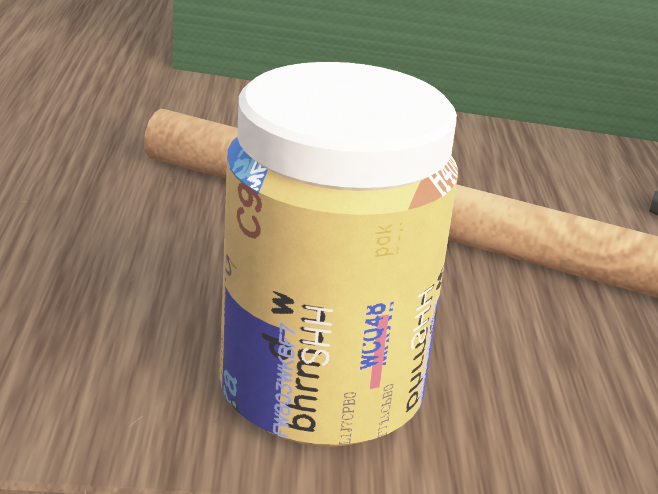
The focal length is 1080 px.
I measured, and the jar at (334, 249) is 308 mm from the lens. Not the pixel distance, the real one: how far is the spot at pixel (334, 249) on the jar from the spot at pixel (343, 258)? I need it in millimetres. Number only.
4
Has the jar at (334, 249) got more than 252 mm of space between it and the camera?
yes
